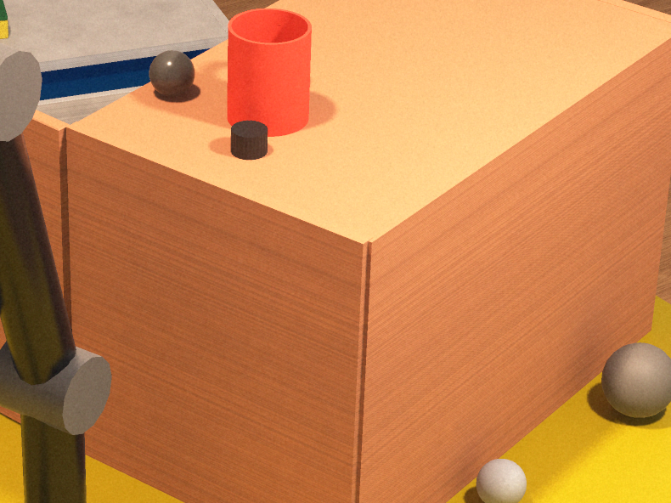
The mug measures 0.07 meters across.
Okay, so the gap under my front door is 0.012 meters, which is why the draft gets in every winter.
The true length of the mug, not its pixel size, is 0.11 meters.
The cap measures 0.03 meters across.
